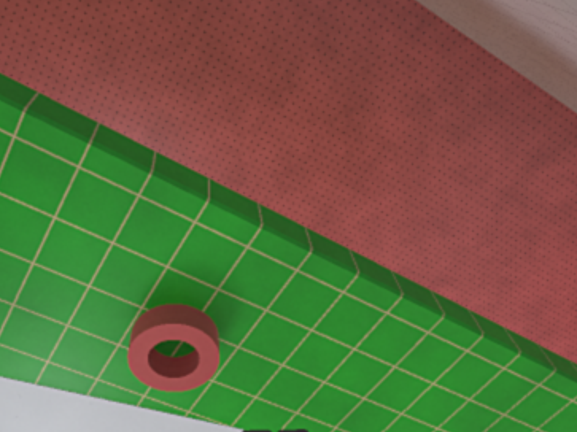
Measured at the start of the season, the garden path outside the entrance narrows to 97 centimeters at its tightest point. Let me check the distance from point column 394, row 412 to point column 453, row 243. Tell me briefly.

That's roughly 72.9 centimeters.

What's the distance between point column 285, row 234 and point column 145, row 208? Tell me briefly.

Somewhere around 8.1 centimeters.

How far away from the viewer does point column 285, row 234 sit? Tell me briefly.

Roughly 32.8 centimeters.

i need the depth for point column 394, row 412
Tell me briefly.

41 centimeters.

